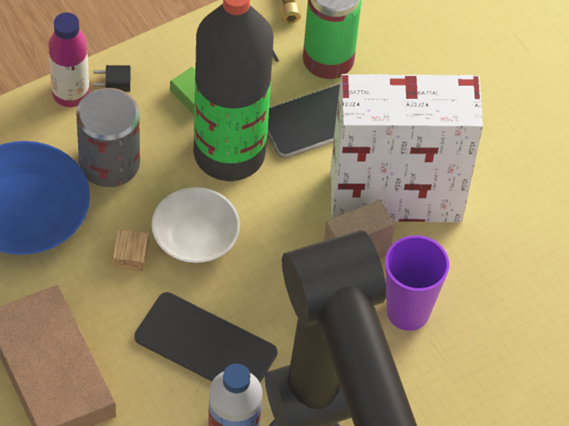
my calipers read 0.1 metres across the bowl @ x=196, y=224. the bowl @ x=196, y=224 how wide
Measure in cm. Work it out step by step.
Real size = 10.0 cm, as given
There's nothing to calculate: the width is 10.0 cm.
